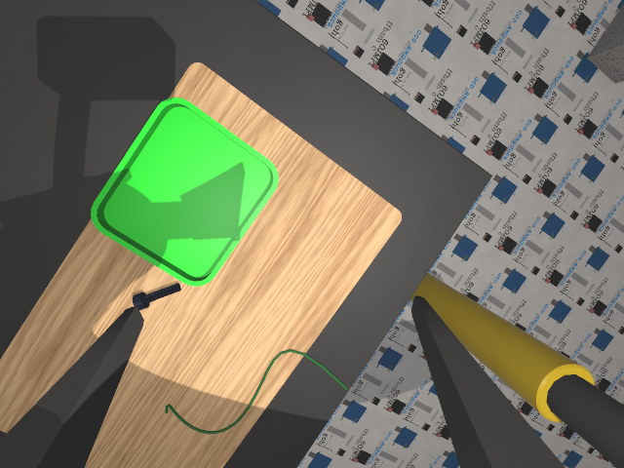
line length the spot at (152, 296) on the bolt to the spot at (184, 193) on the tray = 12.3 centimeters
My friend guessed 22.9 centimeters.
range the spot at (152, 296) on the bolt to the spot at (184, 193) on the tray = 12.3 centimeters
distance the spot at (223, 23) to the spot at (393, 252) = 32.1 centimeters
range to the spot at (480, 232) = 124.1 centimeters
